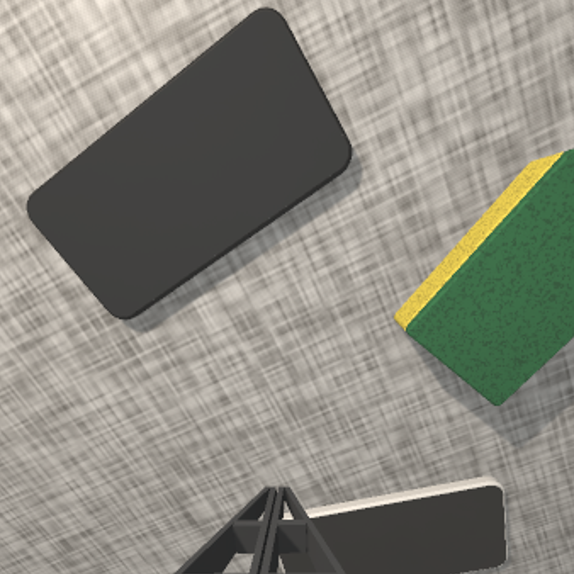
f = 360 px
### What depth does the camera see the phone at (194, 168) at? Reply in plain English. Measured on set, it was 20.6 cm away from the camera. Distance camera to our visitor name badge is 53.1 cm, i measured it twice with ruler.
The distance between the lens and the phone at (194, 168) is 20.6 cm.

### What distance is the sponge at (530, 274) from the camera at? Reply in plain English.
The depth at the sponge at (530, 274) is 17.5 cm.

